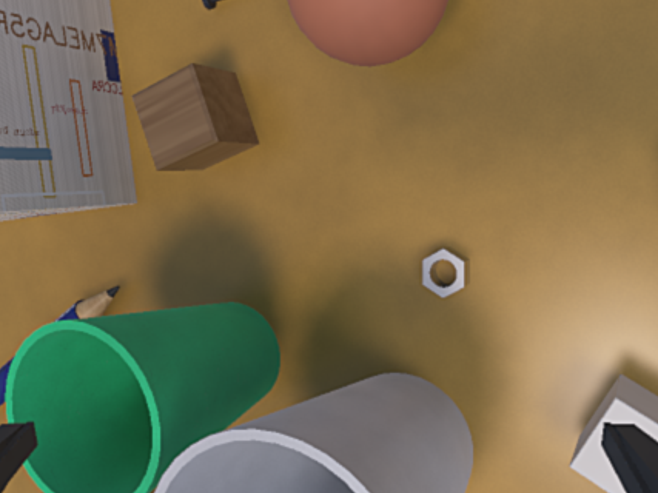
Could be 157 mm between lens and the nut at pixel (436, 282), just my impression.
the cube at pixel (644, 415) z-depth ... 211 mm
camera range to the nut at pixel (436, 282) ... 261 mm
